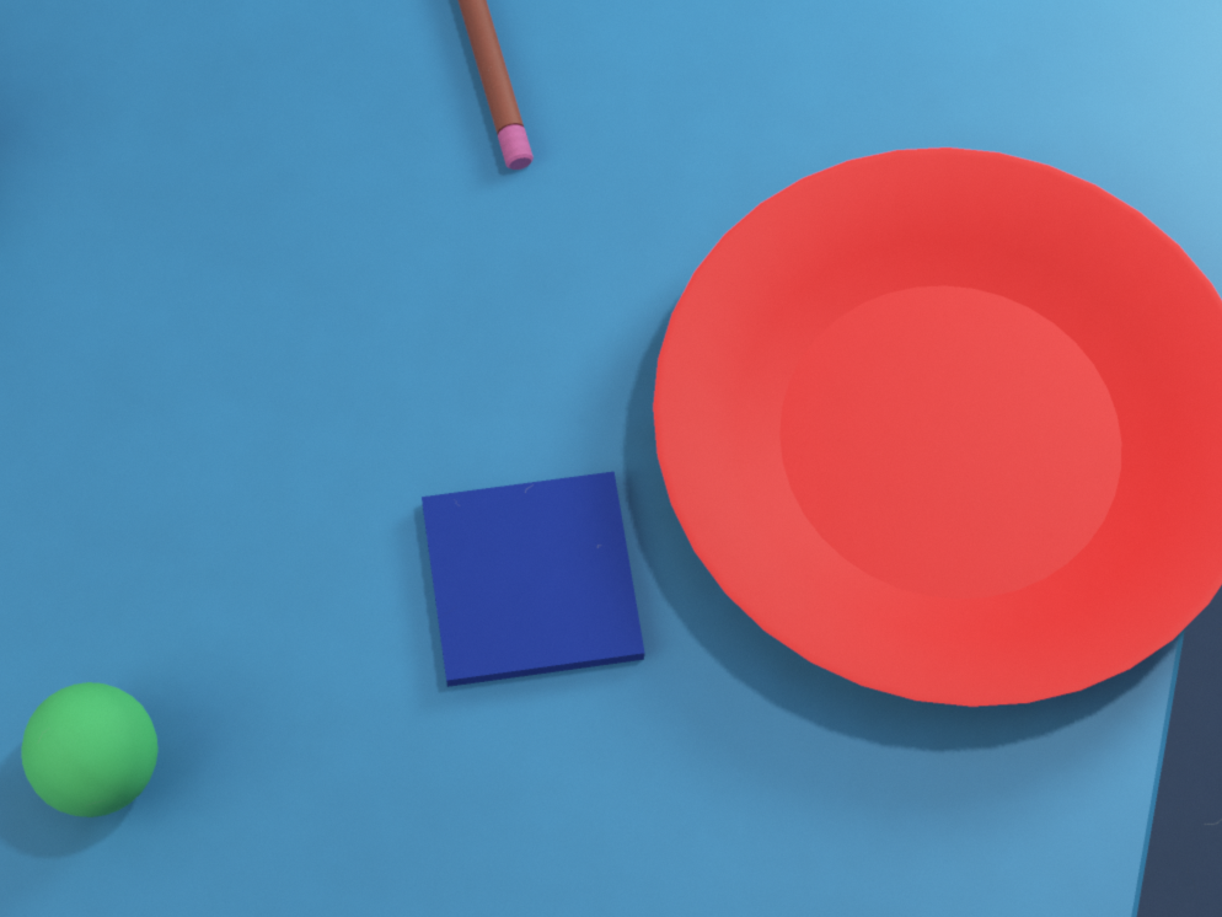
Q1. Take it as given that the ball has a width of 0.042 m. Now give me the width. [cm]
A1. 4.2 centimeters wide.

